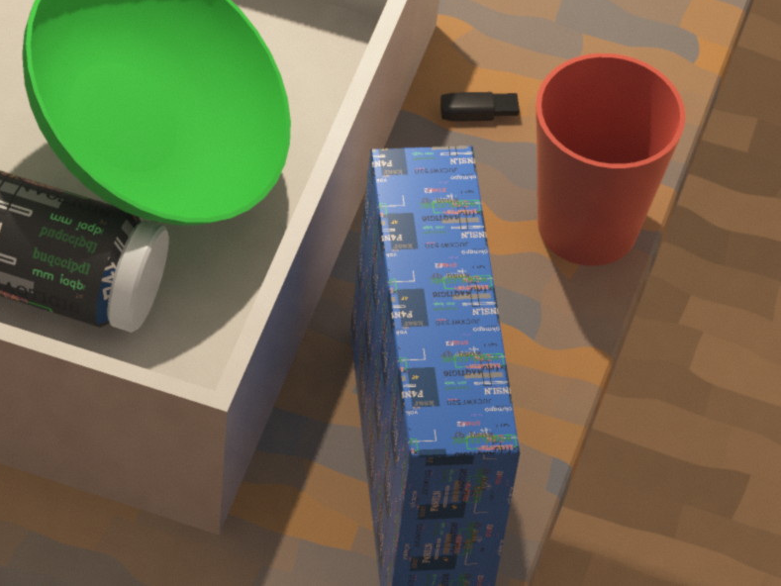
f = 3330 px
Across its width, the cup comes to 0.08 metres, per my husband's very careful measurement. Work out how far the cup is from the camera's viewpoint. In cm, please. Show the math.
Actual size ≈ 8.0 cm (from the question)
Opposite edges: (536, 159), (670, 159)
Size in the image = 670 - 536 = 134 px
Distance from the camera = focal length × actual size / size in the image = 3330 × 8.0 / 134 = 198.8 cm
